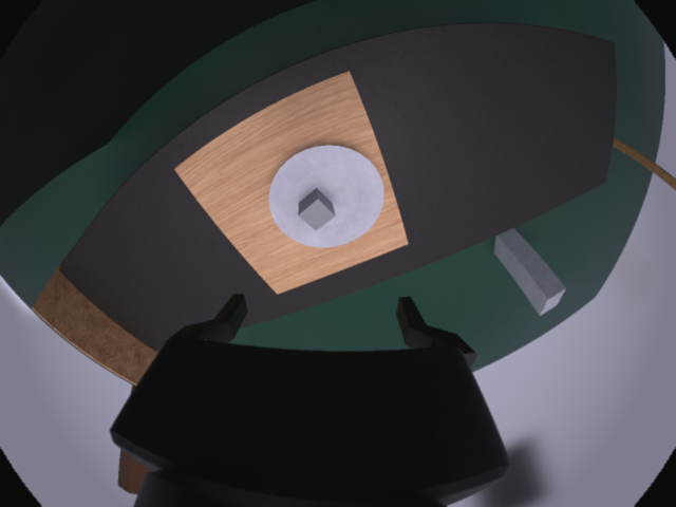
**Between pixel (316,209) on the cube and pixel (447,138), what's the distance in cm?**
26.6

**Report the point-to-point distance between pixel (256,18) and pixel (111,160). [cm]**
94.1

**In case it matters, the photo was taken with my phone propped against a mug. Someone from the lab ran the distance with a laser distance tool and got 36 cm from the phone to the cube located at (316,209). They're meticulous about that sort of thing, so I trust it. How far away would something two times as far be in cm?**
72

